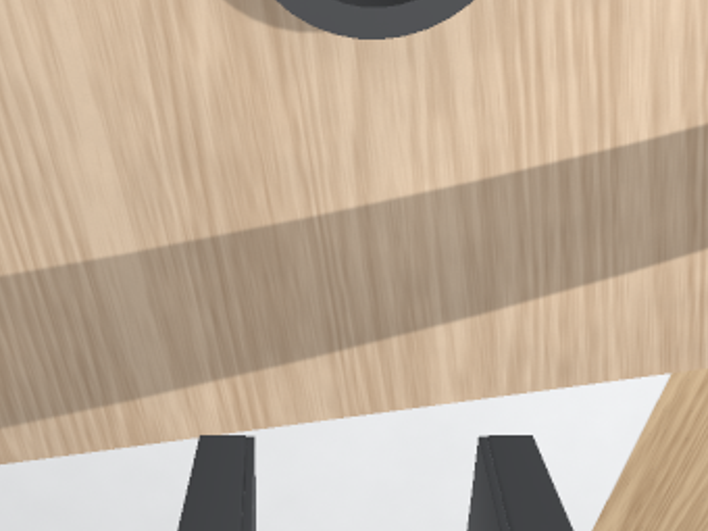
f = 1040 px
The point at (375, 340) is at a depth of 0.476 meters.
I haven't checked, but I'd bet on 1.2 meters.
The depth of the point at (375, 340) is 0.476 meters.
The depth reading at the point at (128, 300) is 0.455 meters.
